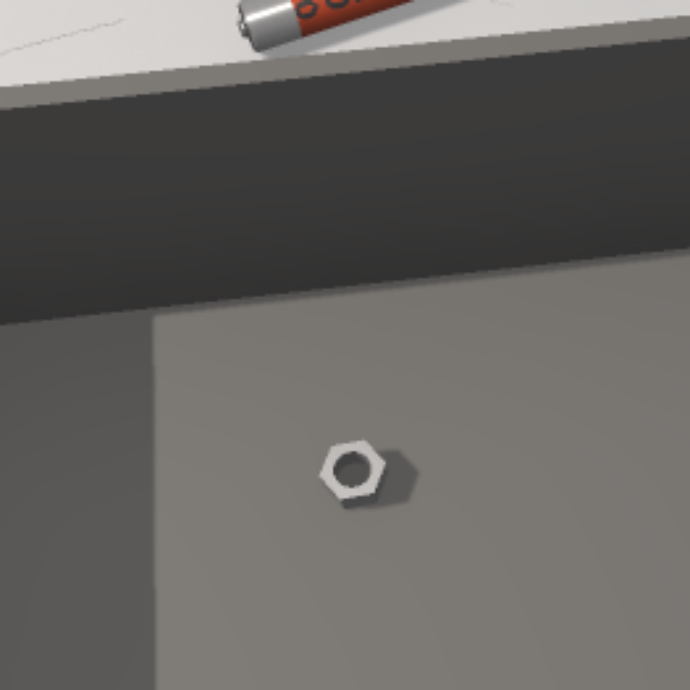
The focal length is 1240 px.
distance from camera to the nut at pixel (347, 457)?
Estimated at 0.208 m.
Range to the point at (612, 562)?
0.197 m or so.
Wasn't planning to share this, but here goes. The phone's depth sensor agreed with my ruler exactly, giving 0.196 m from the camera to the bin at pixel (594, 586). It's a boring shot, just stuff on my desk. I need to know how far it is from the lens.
0.196 m from the camera.
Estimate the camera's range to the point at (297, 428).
0.215 m.
